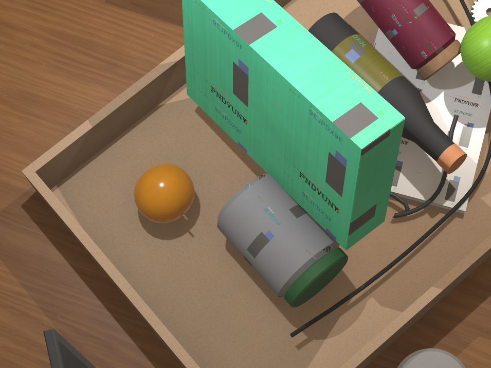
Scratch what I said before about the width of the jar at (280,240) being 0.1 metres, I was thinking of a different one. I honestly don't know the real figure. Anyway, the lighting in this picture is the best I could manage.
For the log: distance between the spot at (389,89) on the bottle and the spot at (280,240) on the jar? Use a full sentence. Taking depth into account, the spot at (389,89) on the bottle and the spot at (280,240) on the jar are 0.22 metres apart.
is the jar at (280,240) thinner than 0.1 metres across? yes
